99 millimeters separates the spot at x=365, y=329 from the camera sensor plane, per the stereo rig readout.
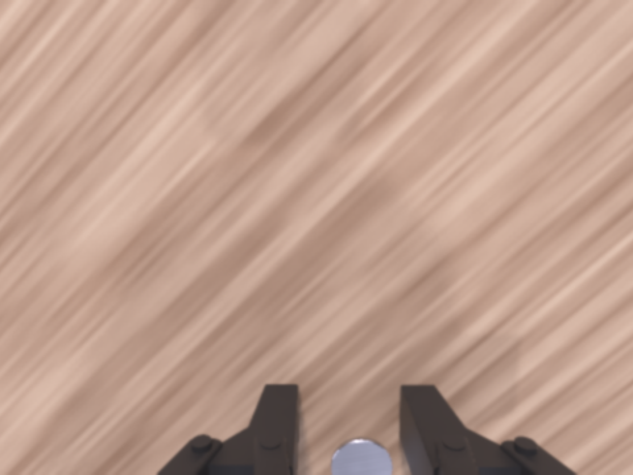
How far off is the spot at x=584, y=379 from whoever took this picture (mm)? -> 101 millimeters.
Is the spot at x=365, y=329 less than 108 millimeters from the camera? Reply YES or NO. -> YES.
